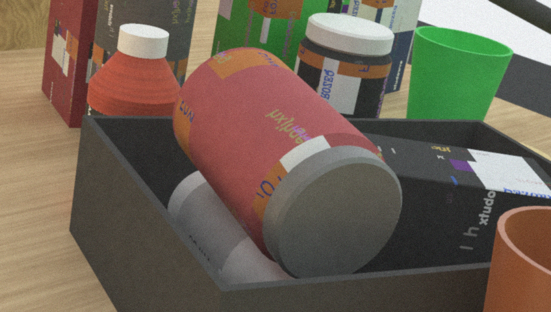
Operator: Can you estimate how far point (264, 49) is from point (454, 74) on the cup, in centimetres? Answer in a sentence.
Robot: I'd say 18.4 centimetres.
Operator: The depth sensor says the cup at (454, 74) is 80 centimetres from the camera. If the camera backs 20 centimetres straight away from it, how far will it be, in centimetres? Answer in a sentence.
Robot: Going by the figure you gave, it's 100 centimetres.
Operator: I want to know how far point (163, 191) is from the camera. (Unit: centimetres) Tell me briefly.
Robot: 58.2 centimetres from the camera.
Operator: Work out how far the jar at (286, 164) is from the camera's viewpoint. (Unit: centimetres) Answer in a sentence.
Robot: The depth is 42.5 centimetres.
